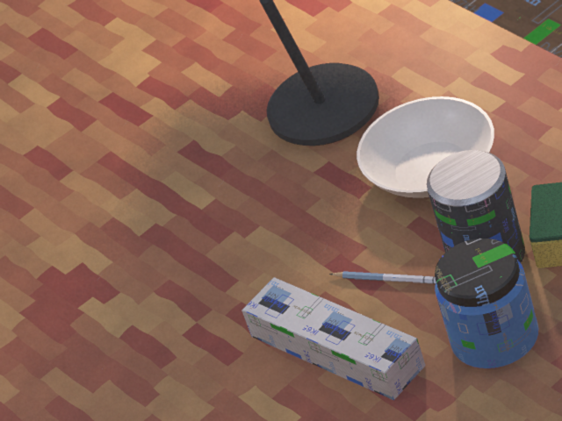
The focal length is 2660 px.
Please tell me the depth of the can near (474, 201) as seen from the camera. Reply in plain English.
In camera coordinates, the can near (474, 201) has a depth of 7.9 feet.
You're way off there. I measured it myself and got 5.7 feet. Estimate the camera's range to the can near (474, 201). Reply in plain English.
Seen from the camera, the can near (474, 201) lies at a depth of 5.7 feet.
